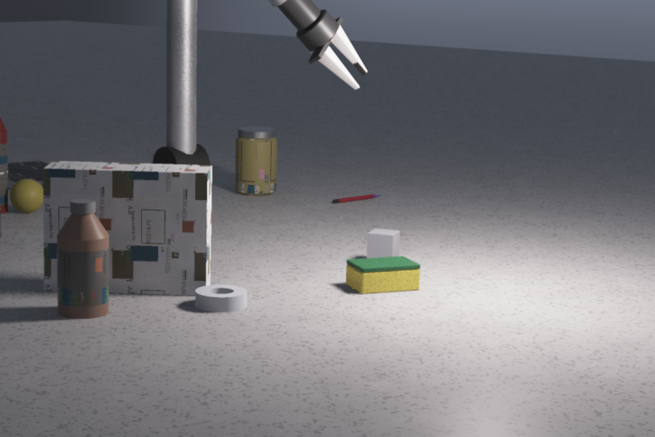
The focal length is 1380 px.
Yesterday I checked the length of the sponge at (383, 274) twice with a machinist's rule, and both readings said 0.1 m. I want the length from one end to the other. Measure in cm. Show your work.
Physical size = 10.0 cm, as given
So the length is 10.0 cm.
